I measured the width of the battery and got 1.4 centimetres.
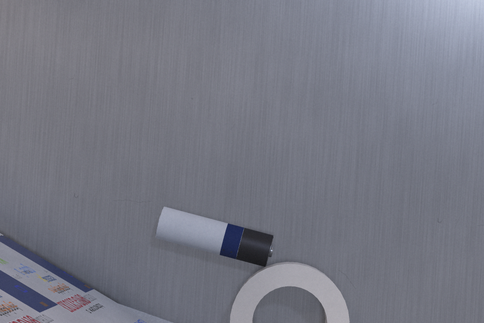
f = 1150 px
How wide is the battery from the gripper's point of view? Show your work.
Physical span: about 1.4 cm (your figure)
There's nothing to calculate: the width is 1.4 cm.
